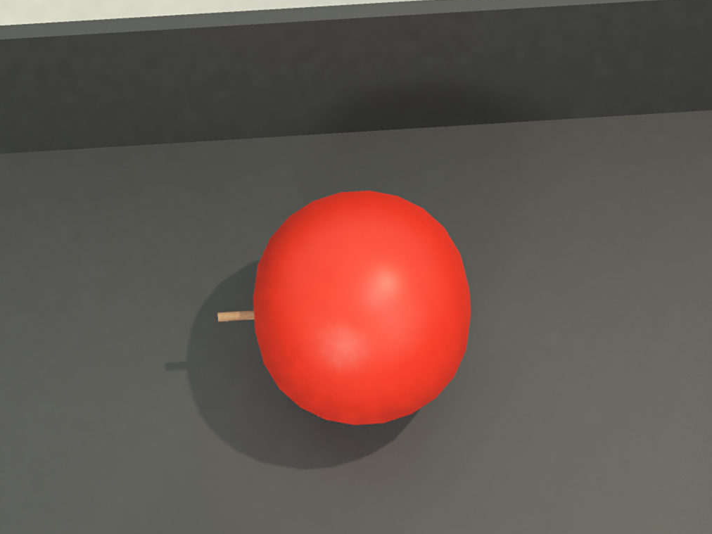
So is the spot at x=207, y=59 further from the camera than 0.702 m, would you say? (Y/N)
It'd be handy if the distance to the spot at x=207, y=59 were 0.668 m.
Y
